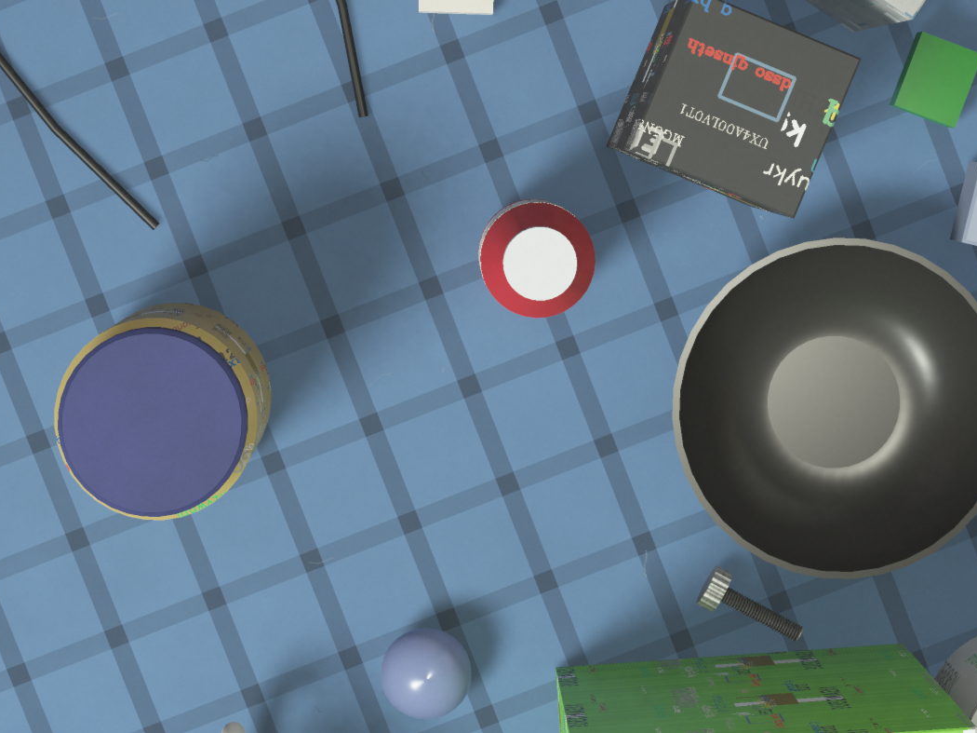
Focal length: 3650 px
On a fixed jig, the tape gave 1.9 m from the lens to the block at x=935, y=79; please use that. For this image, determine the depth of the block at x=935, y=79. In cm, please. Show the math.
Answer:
Distance ≈ 190.0 cm (from the question)
Answer: 190.0 cm
